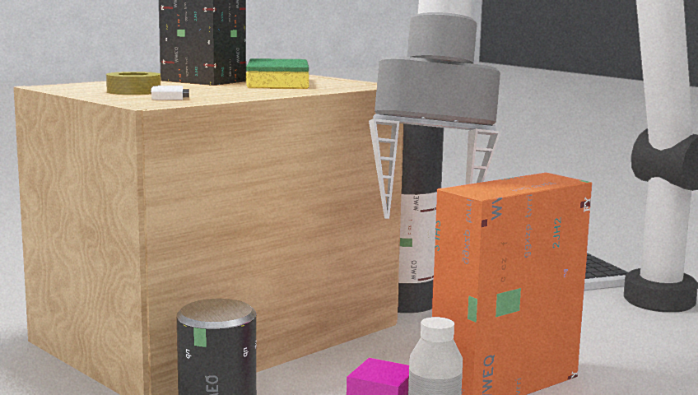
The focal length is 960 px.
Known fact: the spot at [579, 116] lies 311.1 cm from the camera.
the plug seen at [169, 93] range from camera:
95.5 cm
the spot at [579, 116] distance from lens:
311.1 cm
